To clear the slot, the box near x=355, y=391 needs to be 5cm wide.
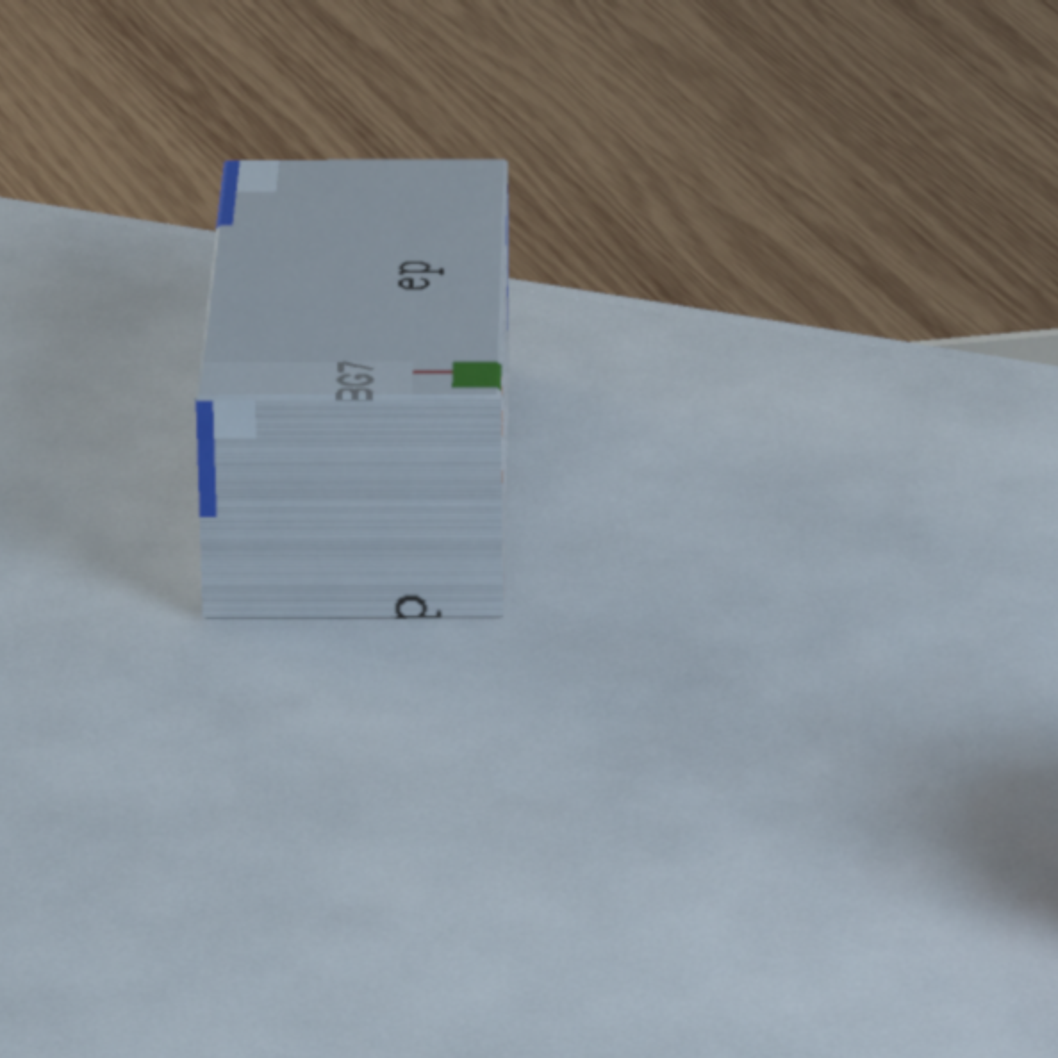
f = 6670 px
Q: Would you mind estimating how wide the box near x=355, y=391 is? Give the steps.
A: Depth: about 122.0 cm
Edges: (197, 389), (507, 389)
Span in pixels = 507 - 197 = 310 px
Physical span = depth * span in pixels / focal length = 122.0 * 310 / 6670 = 5.7 cm
